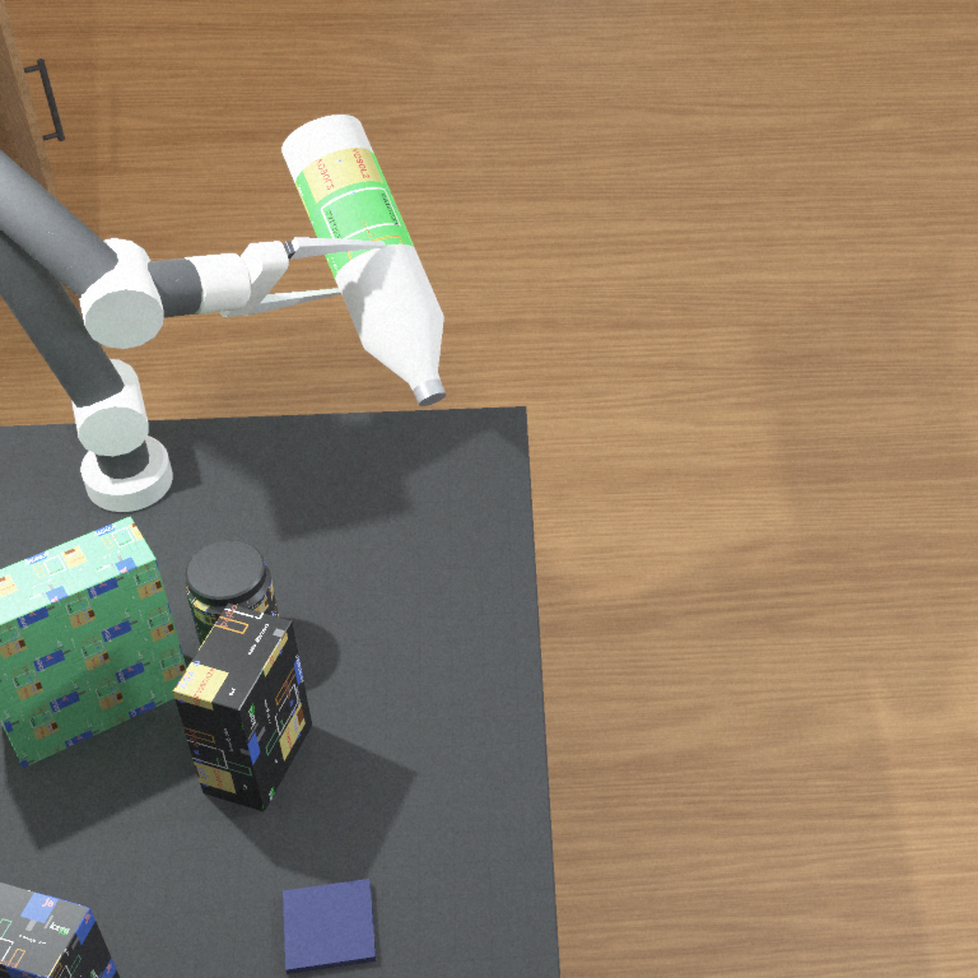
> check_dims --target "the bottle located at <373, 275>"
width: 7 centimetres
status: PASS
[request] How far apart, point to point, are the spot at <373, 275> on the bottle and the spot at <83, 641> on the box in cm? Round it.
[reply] 37 centimetres
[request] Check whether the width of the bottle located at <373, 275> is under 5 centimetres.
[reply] no
